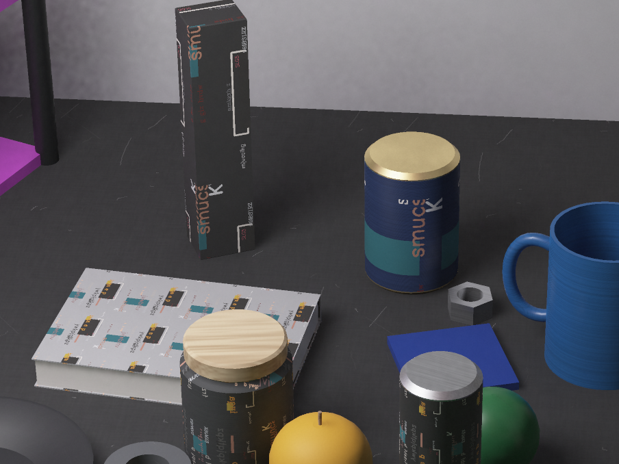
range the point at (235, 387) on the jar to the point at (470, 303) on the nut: 0.3 m.
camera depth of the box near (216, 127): 1.7 m.
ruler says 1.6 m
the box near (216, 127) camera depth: 1.6 m.
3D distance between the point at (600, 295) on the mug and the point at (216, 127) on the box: 0.3 m.
